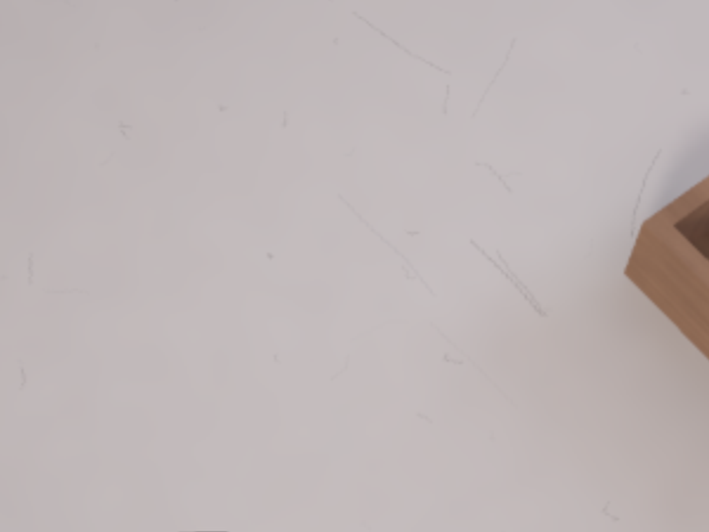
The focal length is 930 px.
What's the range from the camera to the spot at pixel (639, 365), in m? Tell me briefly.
Roughly 0.309 m.
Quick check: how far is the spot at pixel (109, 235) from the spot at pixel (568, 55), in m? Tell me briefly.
About 0.193 m apart.
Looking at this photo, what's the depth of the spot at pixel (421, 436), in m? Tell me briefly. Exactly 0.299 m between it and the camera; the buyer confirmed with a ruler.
The depth is 0.299 m.
